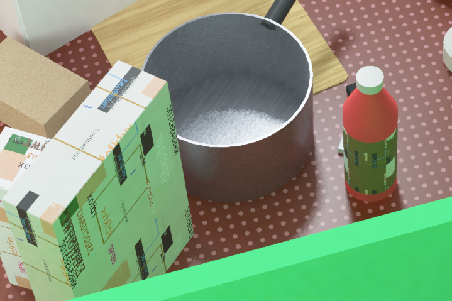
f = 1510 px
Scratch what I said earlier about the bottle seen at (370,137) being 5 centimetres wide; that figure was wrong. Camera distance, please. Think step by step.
Actual span: about 6.0 cm
Edges: (343, 133), (396, 133)
Apparent span = 396 - 343 = 53 px
Depth = focal length * actual span / apparent span = 1510 * 6.0 / 53 = 170.9 cm
